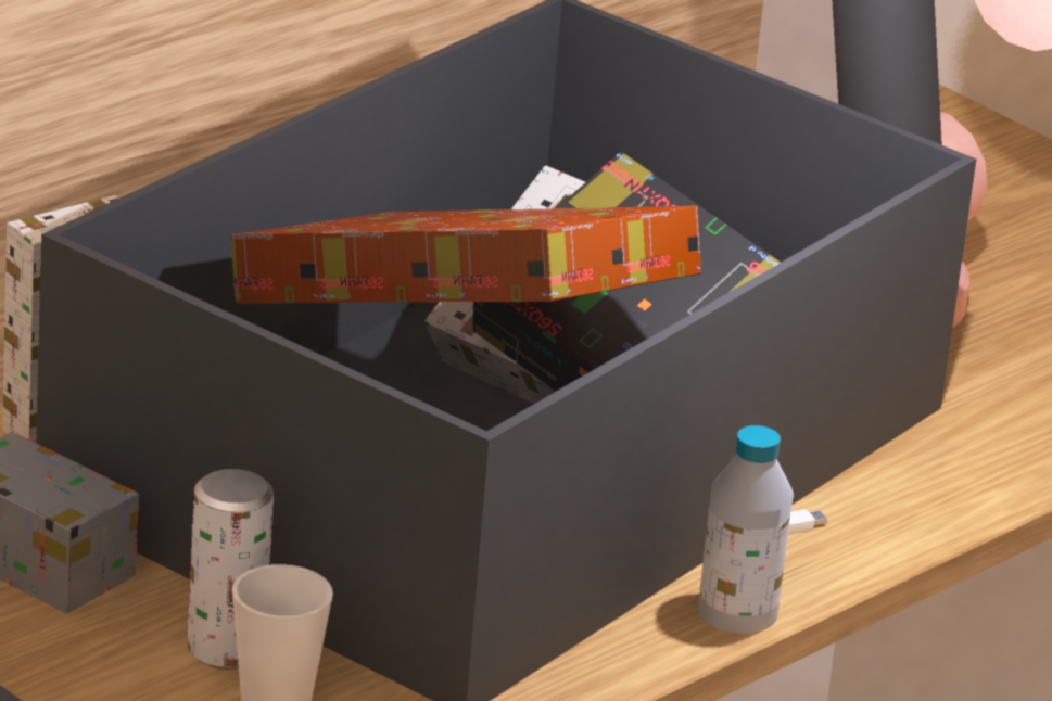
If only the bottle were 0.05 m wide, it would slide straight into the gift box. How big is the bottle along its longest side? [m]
0.15 m

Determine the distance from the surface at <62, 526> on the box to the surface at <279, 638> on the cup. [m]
0.2 m

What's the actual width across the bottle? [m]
0.06 m

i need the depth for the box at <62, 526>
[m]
3.01 m

